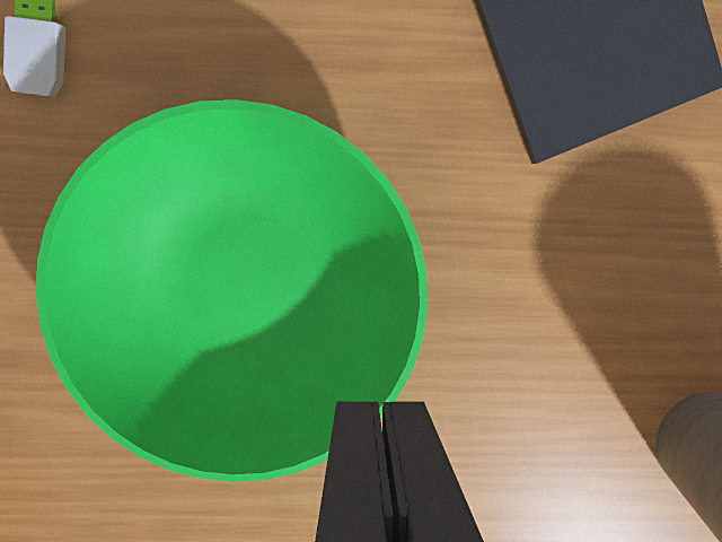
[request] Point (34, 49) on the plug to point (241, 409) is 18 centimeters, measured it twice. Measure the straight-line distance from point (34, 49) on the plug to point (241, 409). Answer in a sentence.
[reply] Between point (34, 49) on the plug and point (241, 409), the distance is 18 centimeters.
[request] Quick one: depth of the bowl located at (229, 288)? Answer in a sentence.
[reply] The bowl located at (229, 288) is at a depth of 27.8 centimeters.
